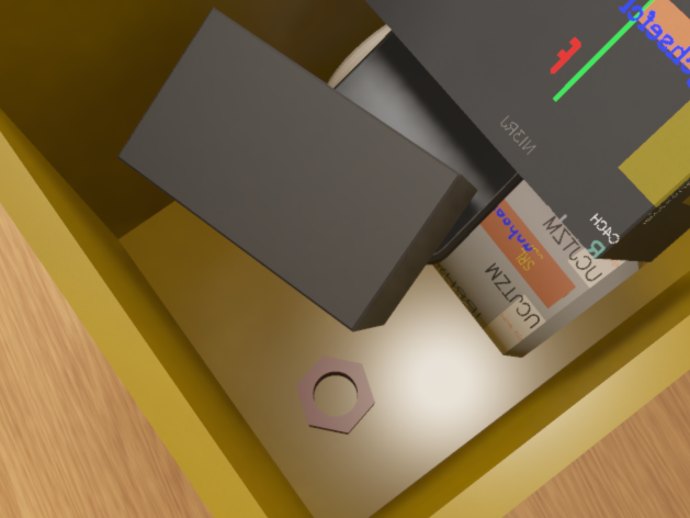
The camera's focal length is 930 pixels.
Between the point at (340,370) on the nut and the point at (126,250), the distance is 12.3 cm.
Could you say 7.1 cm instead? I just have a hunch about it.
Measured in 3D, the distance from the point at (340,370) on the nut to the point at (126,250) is 12.3 cm.
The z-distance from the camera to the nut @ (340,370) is 43 cm.
